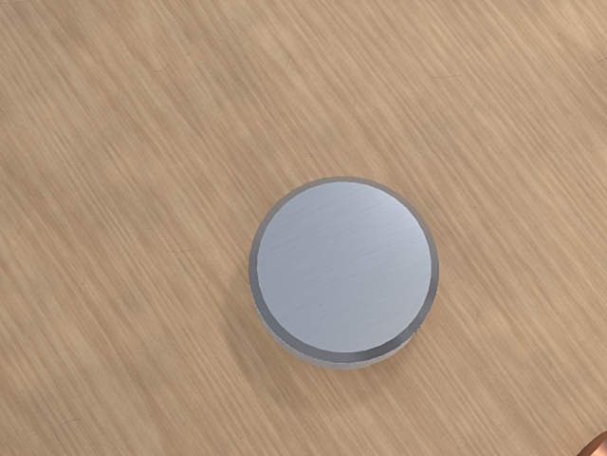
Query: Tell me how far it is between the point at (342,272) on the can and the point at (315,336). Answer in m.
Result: The distance is about 0.03 m.
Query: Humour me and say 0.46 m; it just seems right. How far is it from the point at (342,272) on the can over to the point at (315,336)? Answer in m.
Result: Around 0.03 m.
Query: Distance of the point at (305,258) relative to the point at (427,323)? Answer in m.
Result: approx 0.07 m
